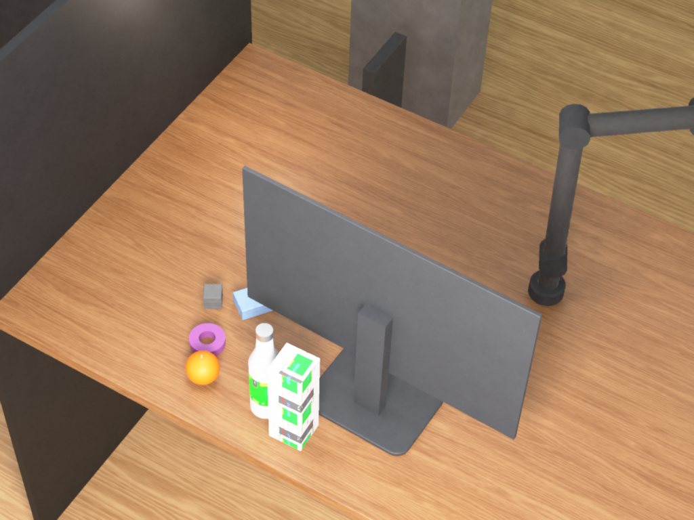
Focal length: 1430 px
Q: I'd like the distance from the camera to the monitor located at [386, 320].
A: It's about 8 feet away.
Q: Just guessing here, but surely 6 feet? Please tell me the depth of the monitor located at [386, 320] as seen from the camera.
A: It's about 8 feet away.
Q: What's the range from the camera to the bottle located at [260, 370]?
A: The depth is 8.3 feet.
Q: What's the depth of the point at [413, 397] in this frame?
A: 8.7 feet, roughly.
